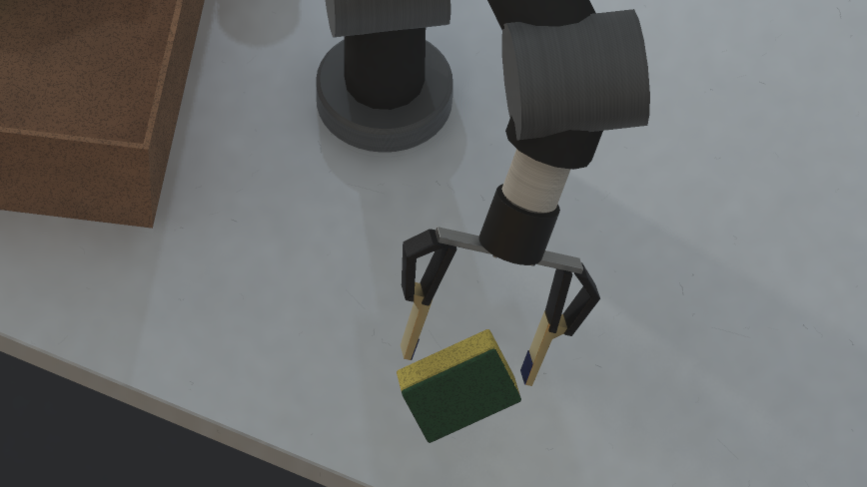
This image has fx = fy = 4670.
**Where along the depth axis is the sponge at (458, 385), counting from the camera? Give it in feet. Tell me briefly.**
Looks like 13.3 feet.

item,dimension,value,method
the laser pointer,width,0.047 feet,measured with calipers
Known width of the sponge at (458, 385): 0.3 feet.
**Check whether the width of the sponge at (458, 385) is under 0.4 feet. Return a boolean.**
True

